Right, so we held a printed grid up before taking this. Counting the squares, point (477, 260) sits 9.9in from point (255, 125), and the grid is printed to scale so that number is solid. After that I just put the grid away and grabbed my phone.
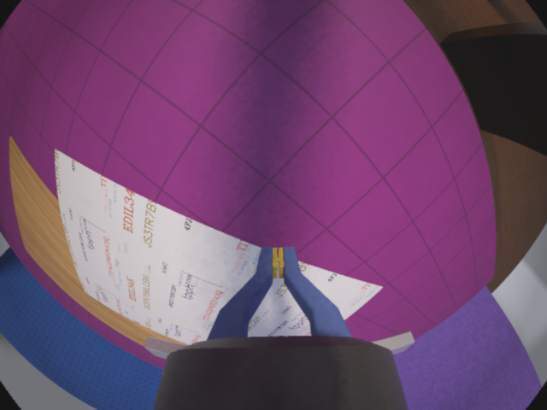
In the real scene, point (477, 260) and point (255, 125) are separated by 9.9in, point to point.
